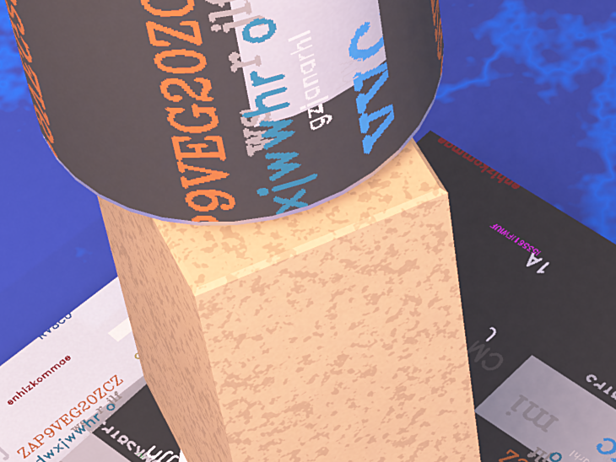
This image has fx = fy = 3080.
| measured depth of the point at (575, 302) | 0.654 m |
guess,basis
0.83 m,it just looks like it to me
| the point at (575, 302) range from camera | 0.654 m |
